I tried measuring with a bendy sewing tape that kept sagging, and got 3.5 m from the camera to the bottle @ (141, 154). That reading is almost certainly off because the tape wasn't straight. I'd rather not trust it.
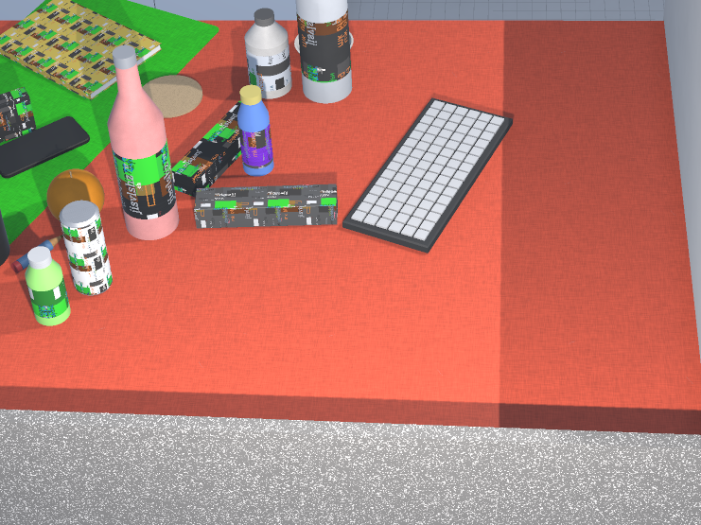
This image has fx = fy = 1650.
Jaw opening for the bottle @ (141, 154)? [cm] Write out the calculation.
Distance ≈ 221.9 cm
Endpoints: (112, 147), (166, 138)
Apparent span = √((166 − 112)² + (147 − 138)²) = 55 px
Real span = distance × apparent span / focal length = 221.9 × 55 / 1650 = 7.4 cm
